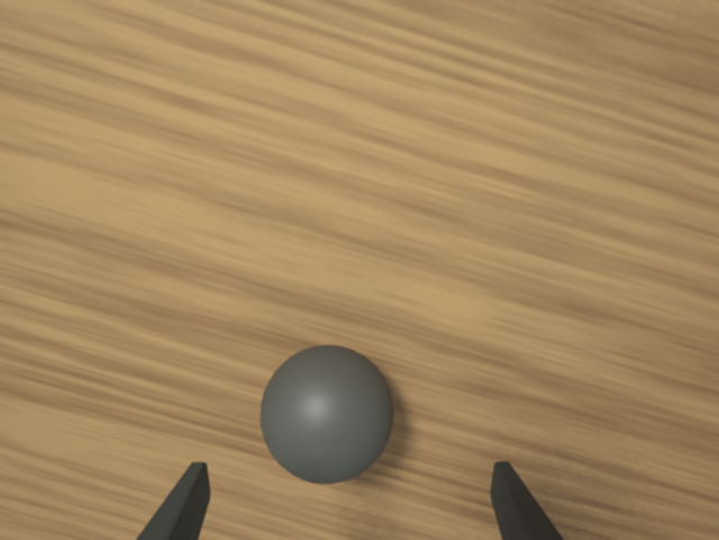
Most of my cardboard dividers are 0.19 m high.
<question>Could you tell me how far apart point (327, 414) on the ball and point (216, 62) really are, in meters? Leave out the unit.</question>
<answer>0.143</answer>
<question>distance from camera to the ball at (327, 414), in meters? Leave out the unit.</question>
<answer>0.181</answer>
